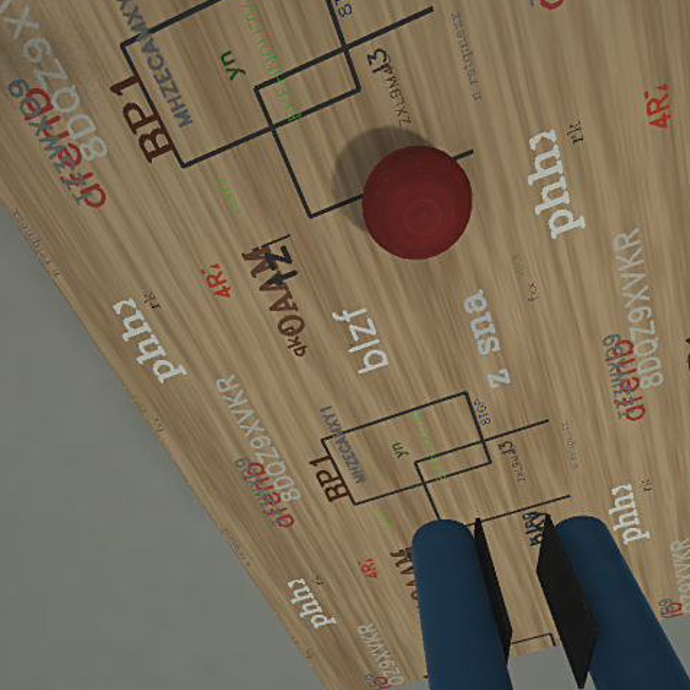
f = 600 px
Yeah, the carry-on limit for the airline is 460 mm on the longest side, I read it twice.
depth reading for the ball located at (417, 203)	338 mm
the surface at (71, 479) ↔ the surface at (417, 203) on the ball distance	1497 mm
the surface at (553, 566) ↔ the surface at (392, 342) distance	342 mm
